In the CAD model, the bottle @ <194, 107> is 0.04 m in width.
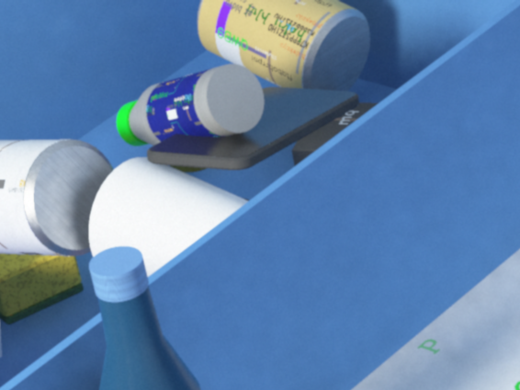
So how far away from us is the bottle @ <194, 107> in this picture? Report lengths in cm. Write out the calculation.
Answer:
Physical span ≈ 4.0 cm (given)
Edge pixels: (181, 77), (196, 135)
Span in the image = √((196 − 181)² + (135 − 77)²) = 60 px
Focal length ≈ 2850 px
Distance = focal length × physical span ÷ span in the image = 2850 × 4.0 ÷ 60 = 190.0 cm
